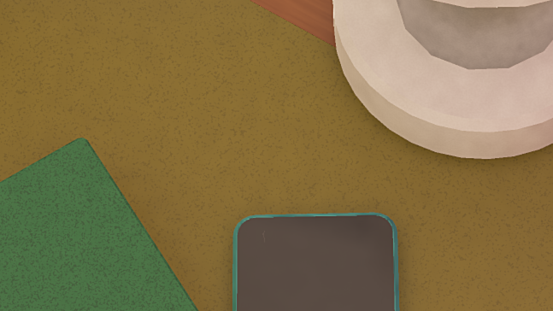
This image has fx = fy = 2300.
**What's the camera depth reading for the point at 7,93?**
101.7 centimeters.

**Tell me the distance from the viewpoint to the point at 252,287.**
96.4 centimeters.

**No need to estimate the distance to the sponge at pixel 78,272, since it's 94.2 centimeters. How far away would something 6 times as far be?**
565.2 centimeters.

